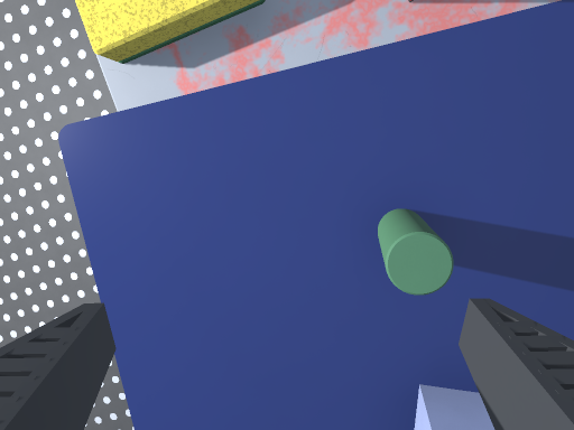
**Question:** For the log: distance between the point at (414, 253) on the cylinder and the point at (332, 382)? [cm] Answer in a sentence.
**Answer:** That's roughly 14.8 cm.

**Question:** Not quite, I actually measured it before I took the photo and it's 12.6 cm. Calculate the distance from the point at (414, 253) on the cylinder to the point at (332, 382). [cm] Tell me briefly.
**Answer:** 12.6 cm

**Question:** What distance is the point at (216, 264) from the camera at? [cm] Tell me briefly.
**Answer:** Depth: 24.9 cm.

